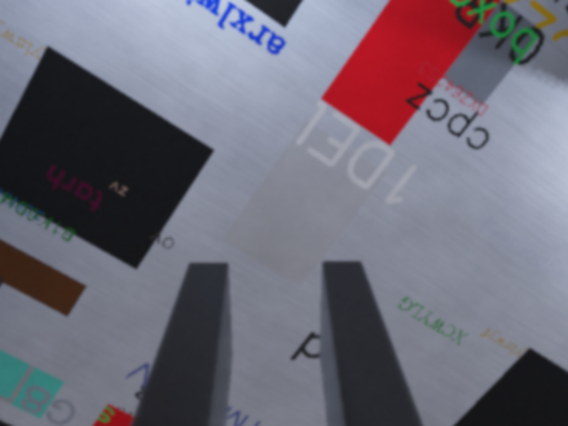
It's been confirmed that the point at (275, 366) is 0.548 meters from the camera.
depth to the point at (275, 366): 0.548 meters
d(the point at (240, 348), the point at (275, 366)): 0.035 meters
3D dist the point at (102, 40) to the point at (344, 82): 0.168 meters
